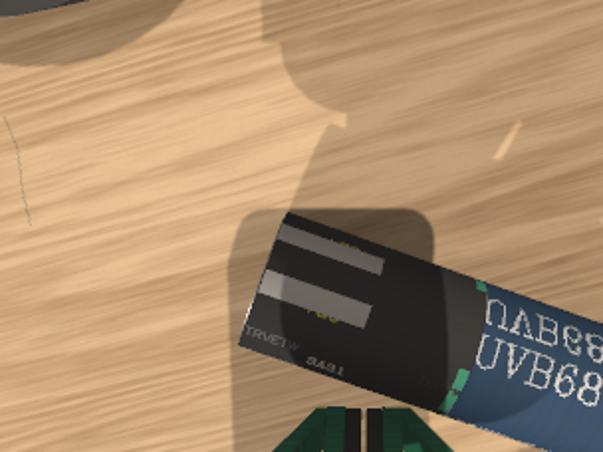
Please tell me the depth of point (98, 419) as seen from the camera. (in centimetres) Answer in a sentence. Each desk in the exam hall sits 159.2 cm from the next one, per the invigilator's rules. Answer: Its depth is about 14.9 cm.
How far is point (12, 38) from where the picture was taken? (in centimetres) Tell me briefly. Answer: Estimated at 12.8 cm.
